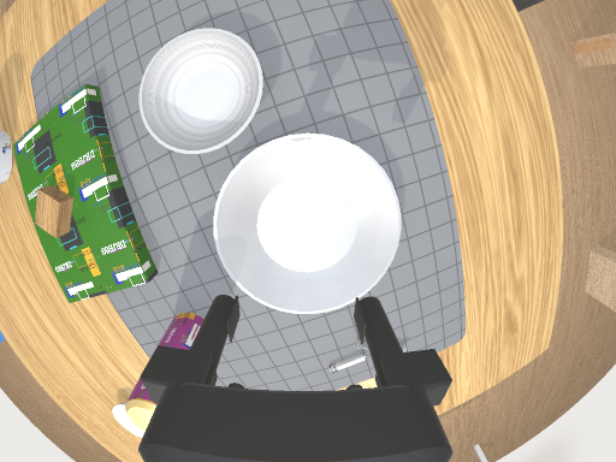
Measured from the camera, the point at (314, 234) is 10 inches away.
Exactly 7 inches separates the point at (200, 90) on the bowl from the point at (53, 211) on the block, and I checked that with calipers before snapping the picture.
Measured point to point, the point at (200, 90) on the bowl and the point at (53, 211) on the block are 7 inches apart.
